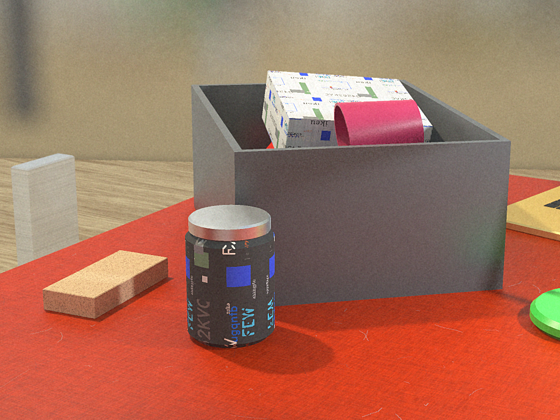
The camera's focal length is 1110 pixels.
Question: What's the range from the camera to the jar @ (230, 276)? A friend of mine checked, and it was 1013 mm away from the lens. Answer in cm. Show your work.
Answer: Distance from the camera = 101.3 cm (your figure)
So the depth is 101.3 cm.
